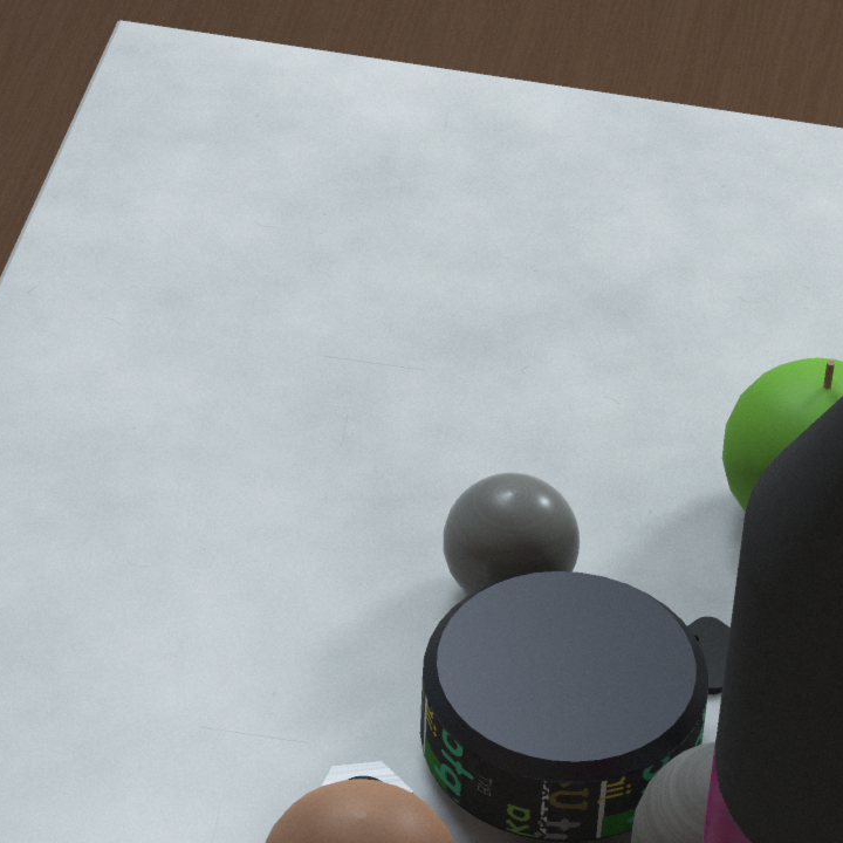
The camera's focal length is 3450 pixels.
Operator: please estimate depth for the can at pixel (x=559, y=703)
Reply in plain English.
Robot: Relative to the camera, the can at pixel (x=559, y=703) sits at a depth of 101 centimetres.
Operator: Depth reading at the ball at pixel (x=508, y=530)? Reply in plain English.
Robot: Relative to the camera, the ball at pixel (x=508, y=530) sits at a depth of 105.6 centimetres.
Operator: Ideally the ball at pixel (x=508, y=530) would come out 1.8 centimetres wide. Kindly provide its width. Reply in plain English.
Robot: Width-wise, the ball at pixel (x=508, y=530) comes in at 4.1 centimetres.
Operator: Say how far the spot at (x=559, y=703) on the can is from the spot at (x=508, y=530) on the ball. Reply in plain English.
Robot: The Euclidean distance from the spot at (x=559, y=703) on the can to the spot at (x=508, y=530) on the ball measures 6.9 centimetres.
